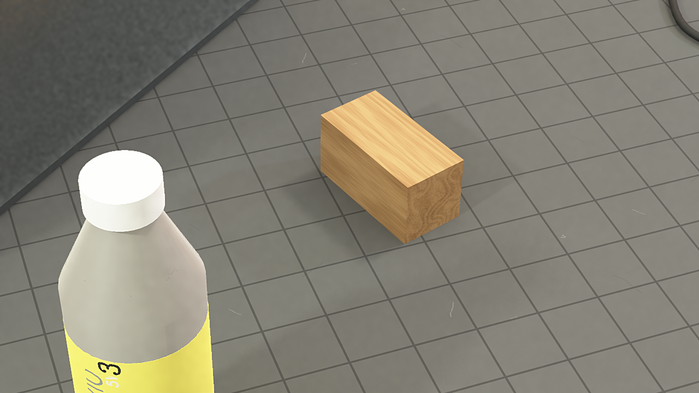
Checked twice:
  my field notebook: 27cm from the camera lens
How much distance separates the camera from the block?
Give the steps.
Real size ~ 5.3 cm
Endpoints: (357, 202), (422, 127)
Apparent size = sqrt((422 - 357)**2 + (202 - 127)**2) = 99 px
Focal length ~ 1440 px
Distance from the camera = focal length * real size / apparent size = 1440 * 5.3 / 99 = 77.1 cm
